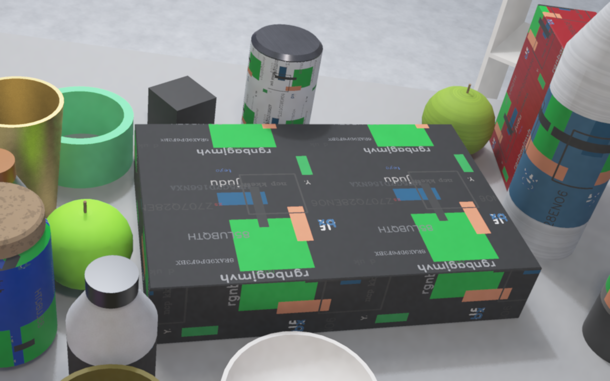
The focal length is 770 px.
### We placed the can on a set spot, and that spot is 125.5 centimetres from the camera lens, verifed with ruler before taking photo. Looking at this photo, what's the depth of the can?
125.5 centimetres

